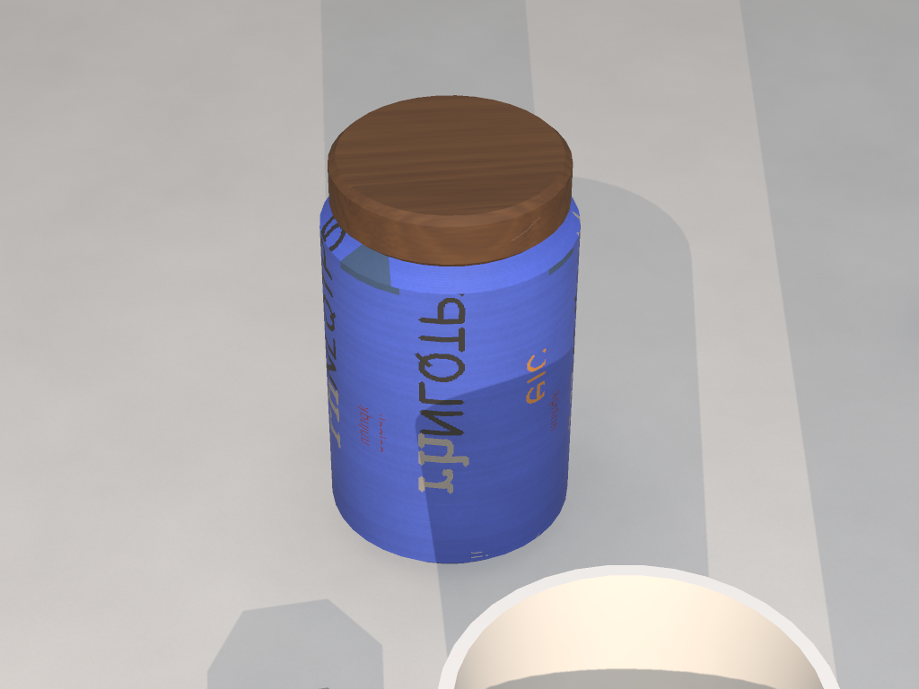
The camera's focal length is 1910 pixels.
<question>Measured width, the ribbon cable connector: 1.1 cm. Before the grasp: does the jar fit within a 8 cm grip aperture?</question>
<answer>Yes.</answer>
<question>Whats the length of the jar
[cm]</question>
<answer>13 cm.</answer>
